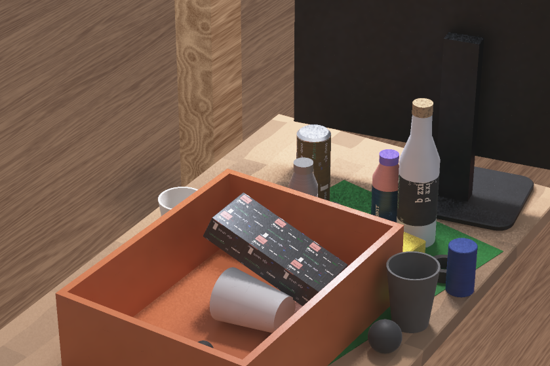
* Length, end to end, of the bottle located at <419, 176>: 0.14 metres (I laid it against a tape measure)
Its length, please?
0.14 metres

